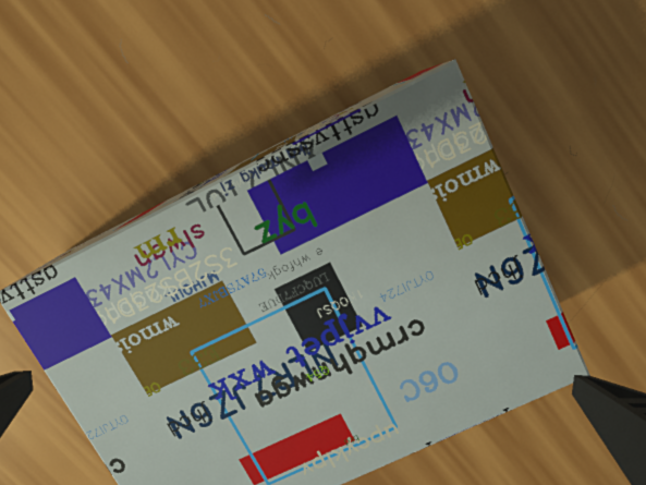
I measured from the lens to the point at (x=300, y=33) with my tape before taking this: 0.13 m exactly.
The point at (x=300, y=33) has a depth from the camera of 0.13 m.
